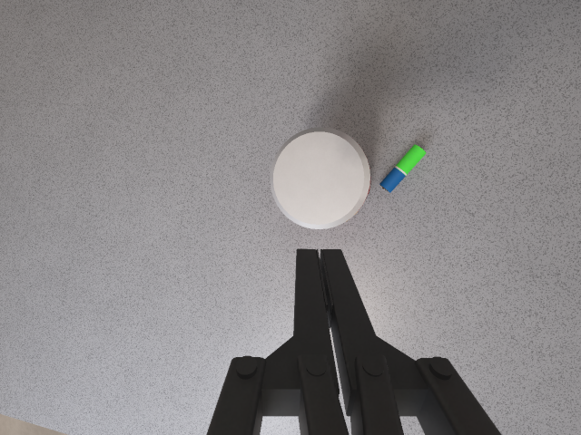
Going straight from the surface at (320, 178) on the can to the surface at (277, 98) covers 160 millimeters.
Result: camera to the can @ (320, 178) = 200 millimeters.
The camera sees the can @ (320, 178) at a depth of 200 millimeters.
